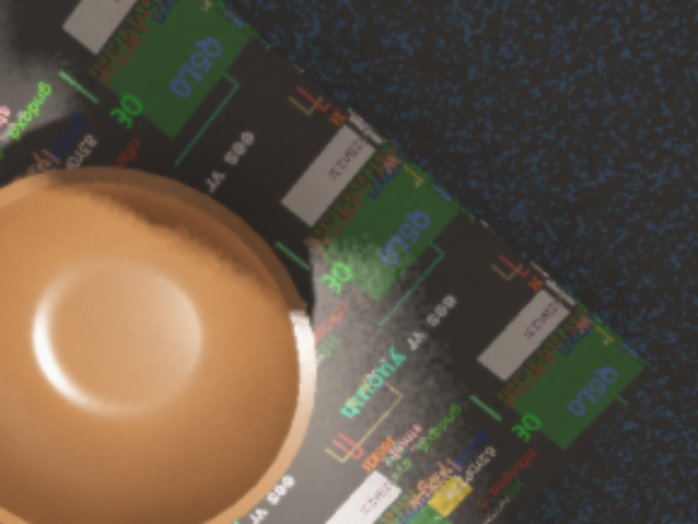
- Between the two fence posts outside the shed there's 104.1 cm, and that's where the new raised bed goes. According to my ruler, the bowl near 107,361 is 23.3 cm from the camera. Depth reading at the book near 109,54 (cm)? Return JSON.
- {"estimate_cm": 21.7}
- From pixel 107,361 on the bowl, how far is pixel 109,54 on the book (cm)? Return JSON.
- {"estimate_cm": 8.4}
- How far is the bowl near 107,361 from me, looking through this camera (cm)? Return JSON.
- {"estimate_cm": 23.3}
